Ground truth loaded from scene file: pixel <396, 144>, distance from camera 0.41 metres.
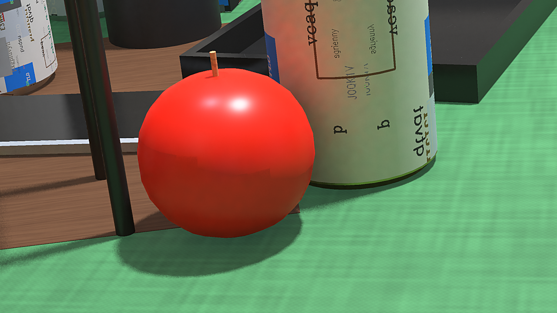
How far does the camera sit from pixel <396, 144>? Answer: 0.41 metres
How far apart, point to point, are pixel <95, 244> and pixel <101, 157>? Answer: Approx. 0.055 metres
